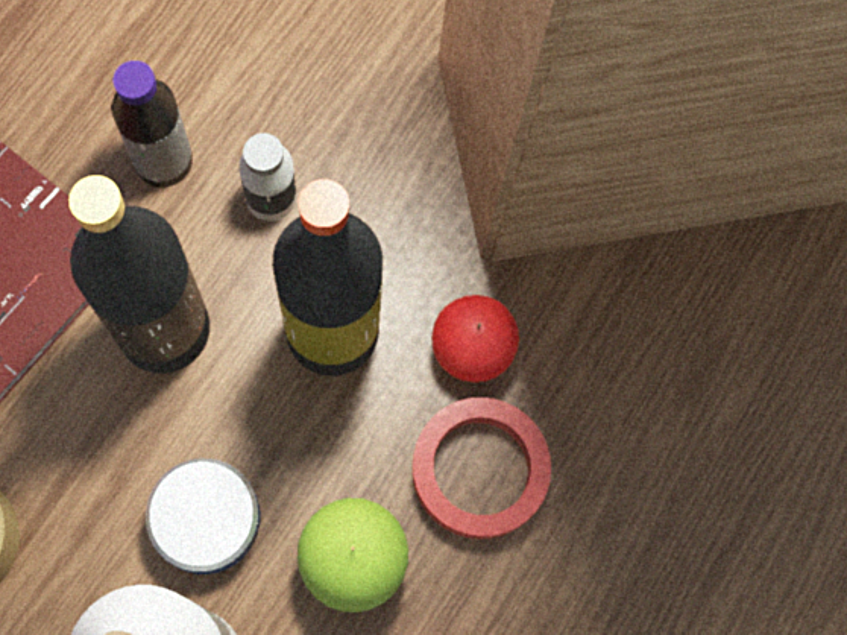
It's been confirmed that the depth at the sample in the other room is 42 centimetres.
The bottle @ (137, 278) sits 89 centimetres from the camera.
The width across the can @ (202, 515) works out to 8 centimetres.
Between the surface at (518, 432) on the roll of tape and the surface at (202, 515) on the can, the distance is 25 centimetres.
